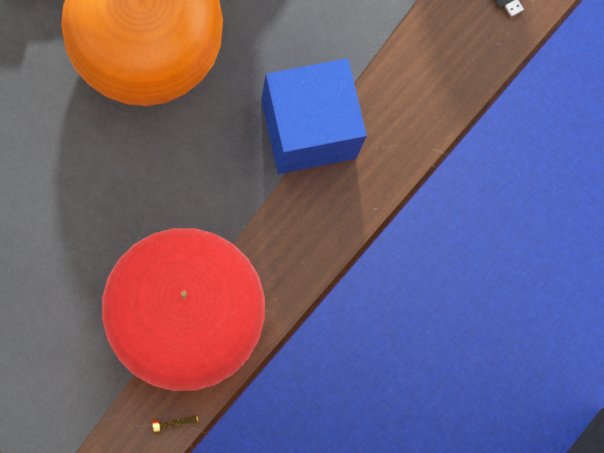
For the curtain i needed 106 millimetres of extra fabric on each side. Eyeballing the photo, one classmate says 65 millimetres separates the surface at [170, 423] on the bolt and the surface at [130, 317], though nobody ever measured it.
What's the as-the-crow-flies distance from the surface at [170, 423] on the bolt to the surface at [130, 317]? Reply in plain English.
Estimated: 73 millimetres.
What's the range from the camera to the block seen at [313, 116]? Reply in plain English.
Maybe 676 millimetres.
